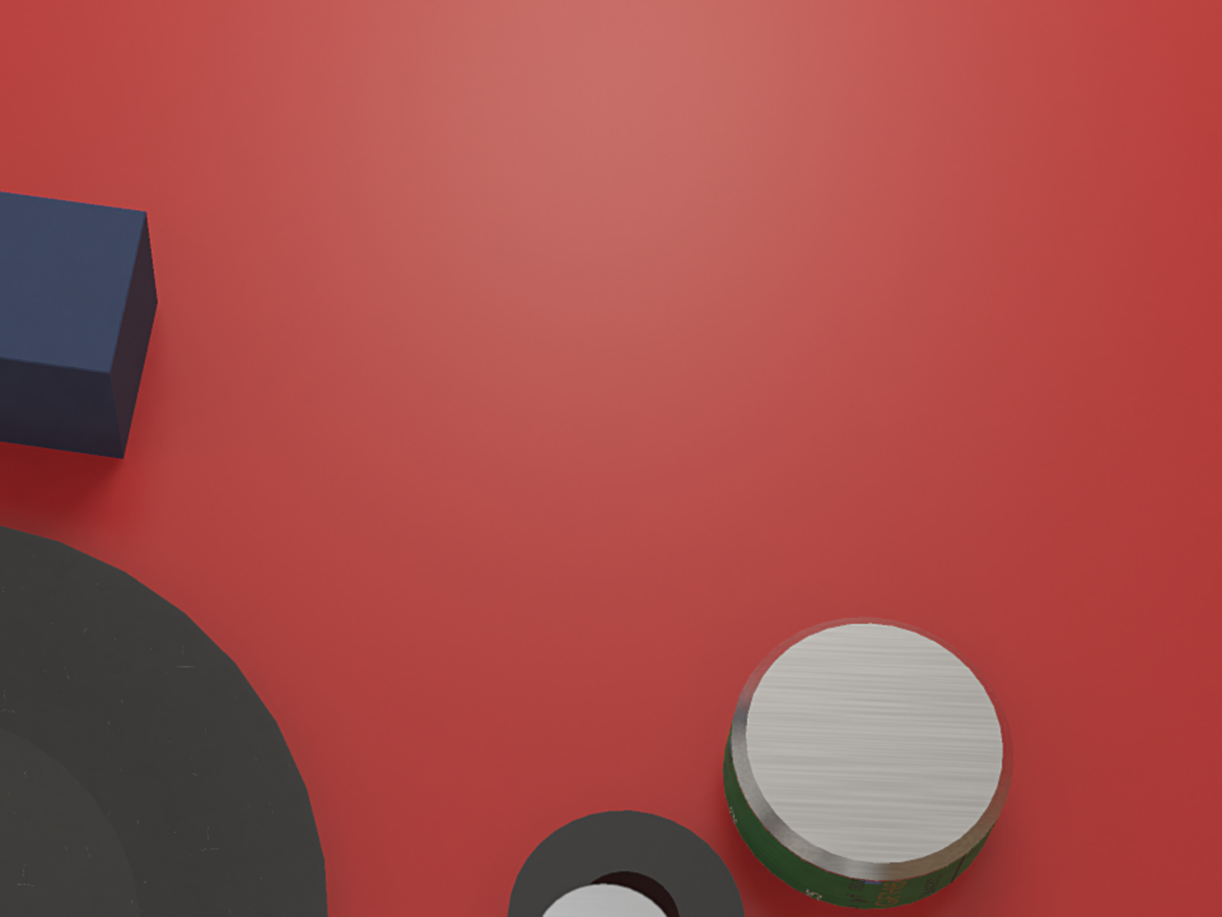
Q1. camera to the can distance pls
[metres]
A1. Close to 0.936 m.

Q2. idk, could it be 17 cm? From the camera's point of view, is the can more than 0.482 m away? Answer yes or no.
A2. yes

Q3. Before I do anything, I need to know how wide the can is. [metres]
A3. The can: about 0.083 m.

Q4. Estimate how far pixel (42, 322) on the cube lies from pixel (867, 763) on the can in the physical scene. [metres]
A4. Estimated: 0.287 m.

